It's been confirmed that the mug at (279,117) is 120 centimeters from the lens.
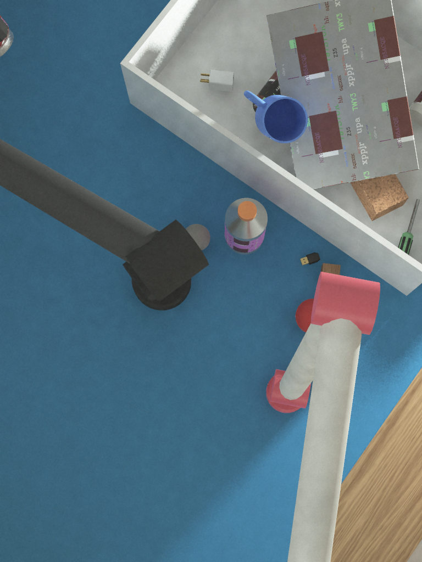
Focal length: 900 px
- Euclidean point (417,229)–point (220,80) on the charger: 35 centimeters
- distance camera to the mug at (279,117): 120 centimeters
